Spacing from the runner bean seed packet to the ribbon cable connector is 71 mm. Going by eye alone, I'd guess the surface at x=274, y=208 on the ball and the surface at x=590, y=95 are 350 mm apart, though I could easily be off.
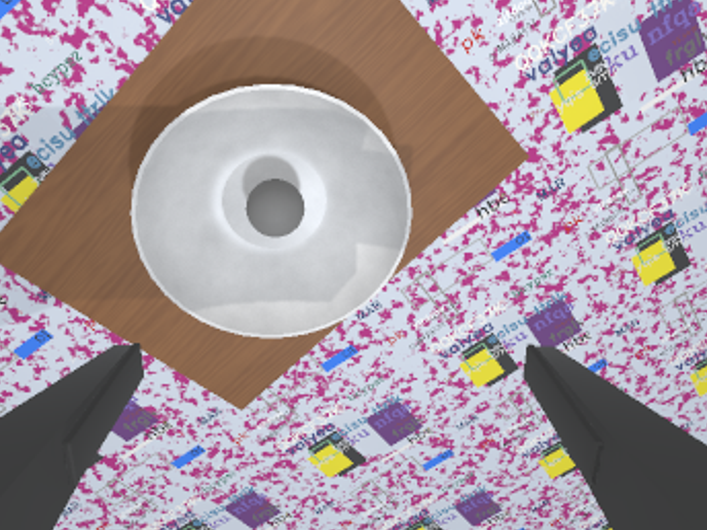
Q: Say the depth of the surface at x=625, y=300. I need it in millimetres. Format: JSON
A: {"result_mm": 525}
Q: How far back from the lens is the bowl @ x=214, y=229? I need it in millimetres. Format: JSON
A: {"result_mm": 416}
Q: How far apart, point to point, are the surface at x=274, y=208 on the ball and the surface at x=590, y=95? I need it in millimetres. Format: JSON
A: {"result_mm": 259}
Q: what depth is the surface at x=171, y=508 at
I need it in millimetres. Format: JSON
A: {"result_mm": 573}
